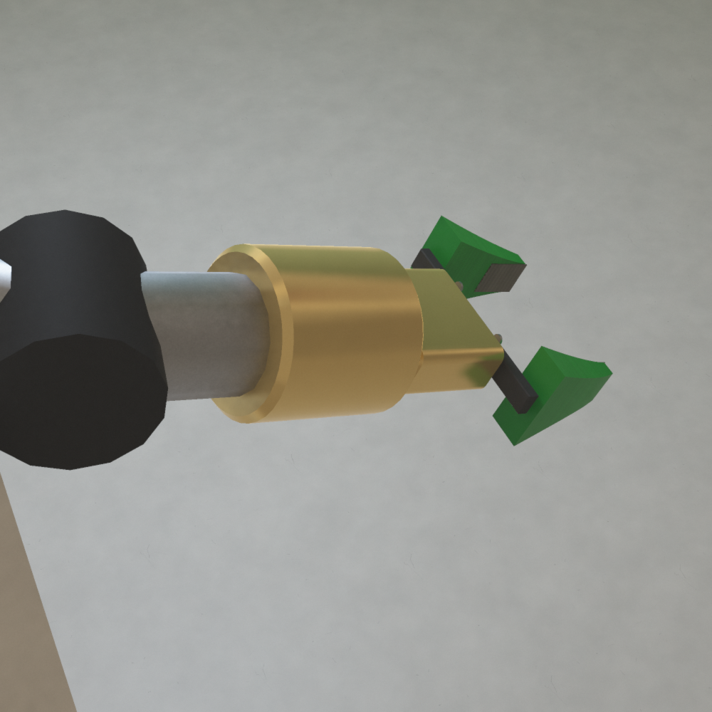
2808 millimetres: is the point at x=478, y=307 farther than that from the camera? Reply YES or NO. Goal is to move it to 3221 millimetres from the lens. NO
